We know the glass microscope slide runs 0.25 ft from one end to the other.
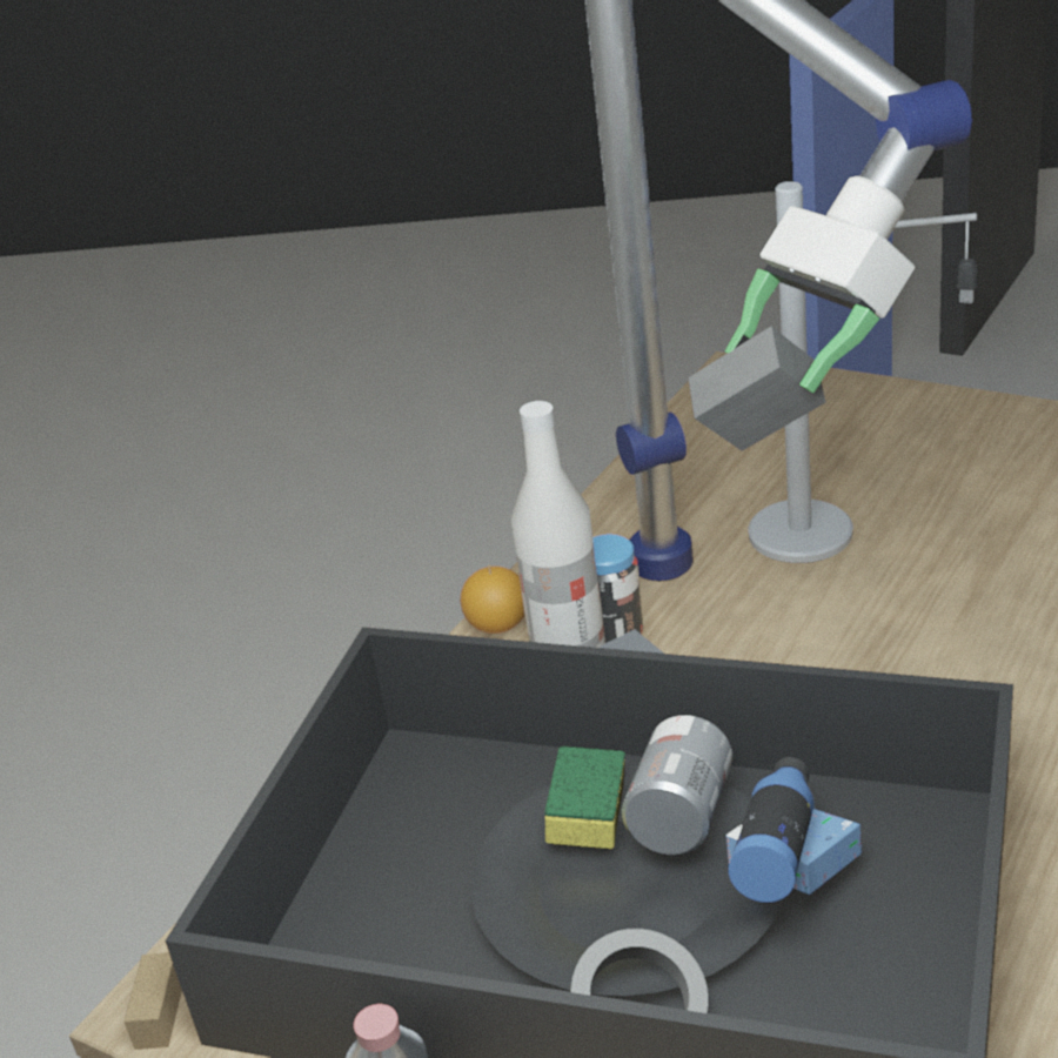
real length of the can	0.4 ft
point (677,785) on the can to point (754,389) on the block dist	1.1 ft
